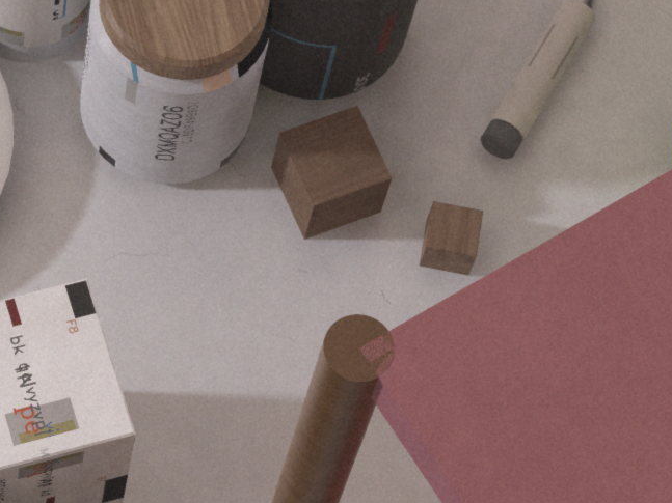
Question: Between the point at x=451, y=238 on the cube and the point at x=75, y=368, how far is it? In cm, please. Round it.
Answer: 20

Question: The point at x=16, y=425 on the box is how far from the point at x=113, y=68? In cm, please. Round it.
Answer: 16

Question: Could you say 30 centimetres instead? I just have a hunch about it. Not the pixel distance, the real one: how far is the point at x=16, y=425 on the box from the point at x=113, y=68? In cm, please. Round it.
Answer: 16

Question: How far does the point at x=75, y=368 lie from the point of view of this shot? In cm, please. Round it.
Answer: 116

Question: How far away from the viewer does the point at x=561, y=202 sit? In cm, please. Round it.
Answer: 134

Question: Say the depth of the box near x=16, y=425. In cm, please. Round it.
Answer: 115

